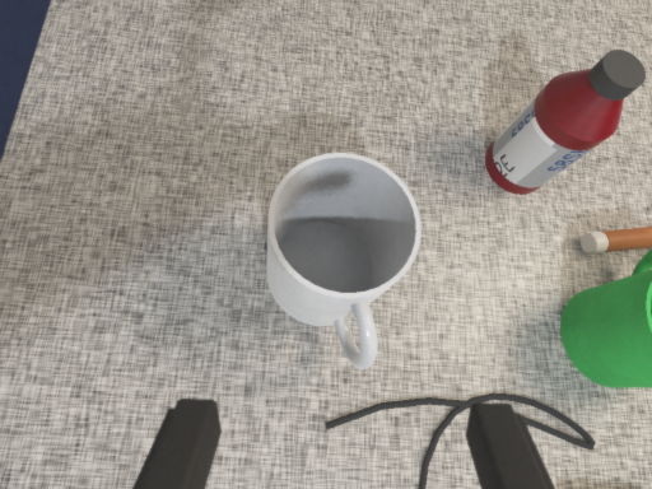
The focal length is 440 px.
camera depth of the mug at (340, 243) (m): 0.362
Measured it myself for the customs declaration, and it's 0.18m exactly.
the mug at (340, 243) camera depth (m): 0.18
